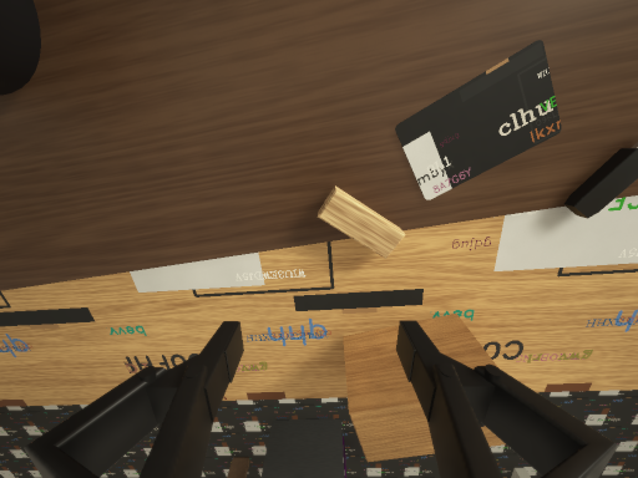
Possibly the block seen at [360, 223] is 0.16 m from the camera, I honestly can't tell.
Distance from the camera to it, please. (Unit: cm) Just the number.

15.4

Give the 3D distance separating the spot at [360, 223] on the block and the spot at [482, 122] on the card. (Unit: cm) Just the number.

9.4

